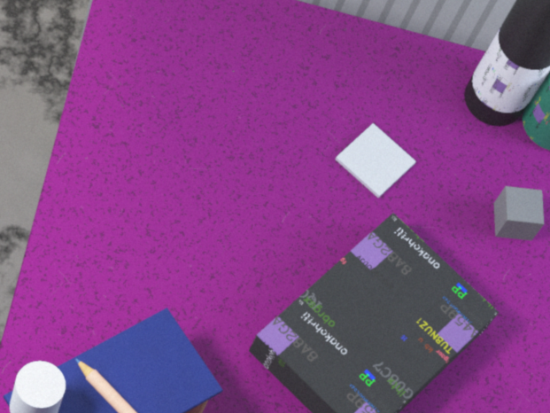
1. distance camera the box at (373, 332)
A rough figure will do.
Depth: 8 ft.
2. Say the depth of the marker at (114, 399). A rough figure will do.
About 8 ft from the camera.
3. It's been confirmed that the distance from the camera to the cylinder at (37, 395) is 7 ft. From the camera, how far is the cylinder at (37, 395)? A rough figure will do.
7 ft, going by the figure you gave.
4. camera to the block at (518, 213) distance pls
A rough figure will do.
The camera is 8 ft from the block at (518, 213).
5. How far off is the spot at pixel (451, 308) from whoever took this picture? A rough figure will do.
That's 8 ft.
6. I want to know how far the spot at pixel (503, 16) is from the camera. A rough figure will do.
Depth: 9 ft.
